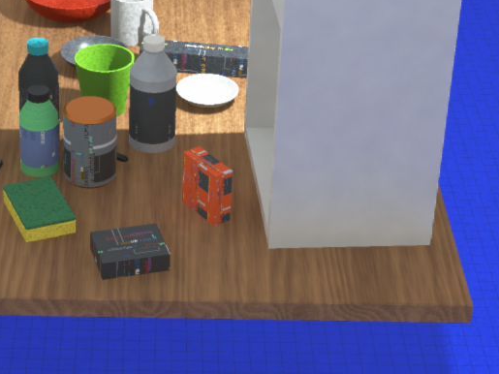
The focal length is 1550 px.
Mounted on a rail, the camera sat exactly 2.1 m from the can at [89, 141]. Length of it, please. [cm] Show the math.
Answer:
Depth = 210.0 cm (your figure)
Endpoints: (90, 96), (90, 187)
Apparent size = 187 - 96 = 91 px
True size = depth * apparent size / focal length = 210.0 * 91 / 1550 = 12.3 cm
